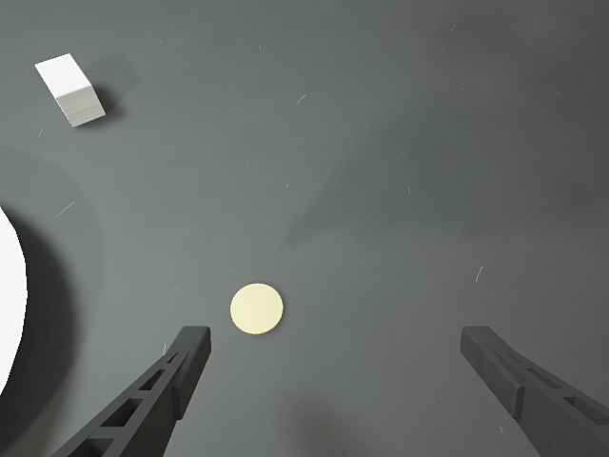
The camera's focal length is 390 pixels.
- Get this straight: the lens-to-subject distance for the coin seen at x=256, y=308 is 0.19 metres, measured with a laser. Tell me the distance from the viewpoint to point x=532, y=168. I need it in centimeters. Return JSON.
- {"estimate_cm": 25.4}
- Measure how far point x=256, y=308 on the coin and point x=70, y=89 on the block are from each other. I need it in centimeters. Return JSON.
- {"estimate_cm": 16.8}
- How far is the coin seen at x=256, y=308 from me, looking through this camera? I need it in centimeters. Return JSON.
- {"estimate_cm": 19}
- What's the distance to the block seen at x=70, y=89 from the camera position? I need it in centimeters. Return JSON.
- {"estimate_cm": 22.5}
